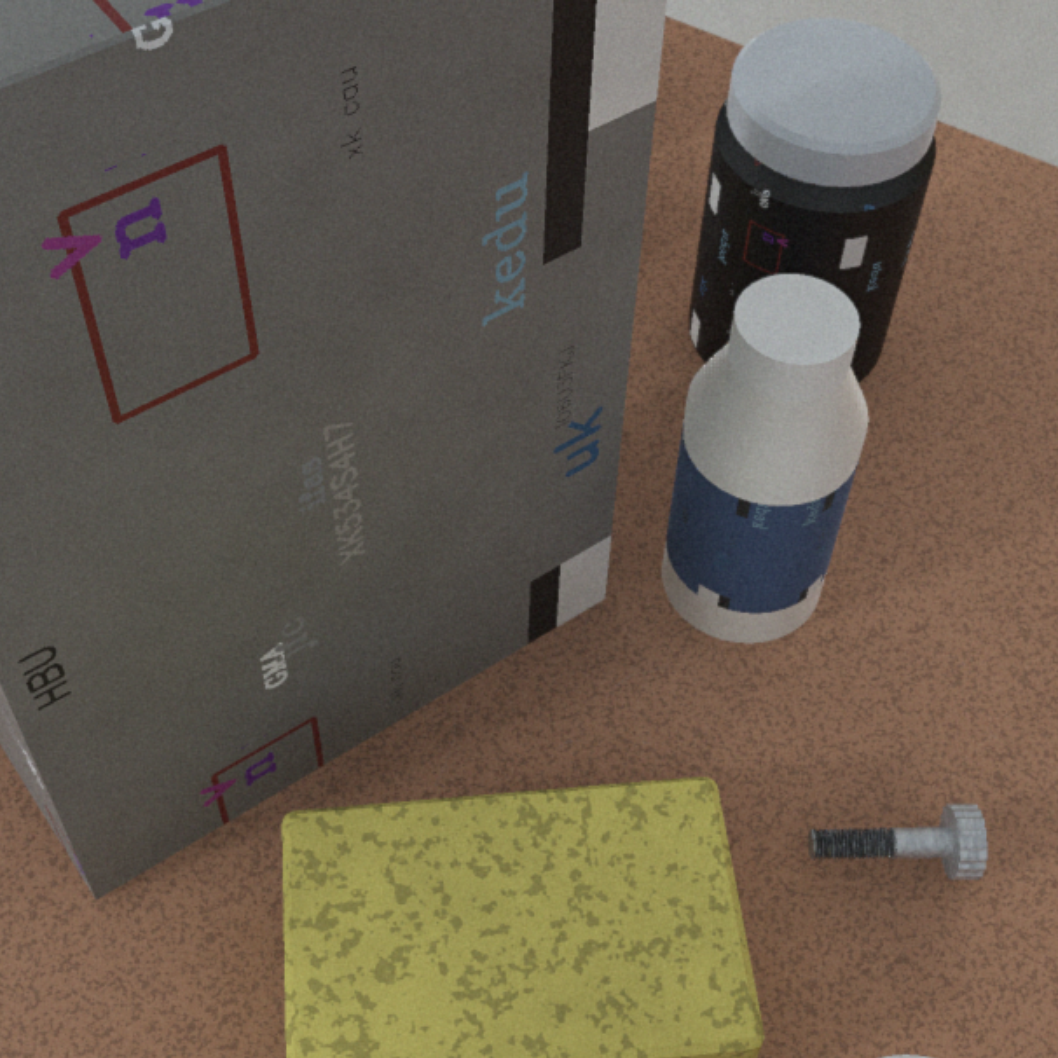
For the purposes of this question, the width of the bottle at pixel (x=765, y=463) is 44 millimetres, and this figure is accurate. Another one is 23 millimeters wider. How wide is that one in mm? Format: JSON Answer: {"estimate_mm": 67}
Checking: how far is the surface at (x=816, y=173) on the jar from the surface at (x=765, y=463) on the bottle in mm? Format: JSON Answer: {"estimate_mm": 90}
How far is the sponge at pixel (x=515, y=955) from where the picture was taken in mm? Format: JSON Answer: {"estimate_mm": 370}
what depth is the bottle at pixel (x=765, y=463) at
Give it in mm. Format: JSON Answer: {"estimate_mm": 405}
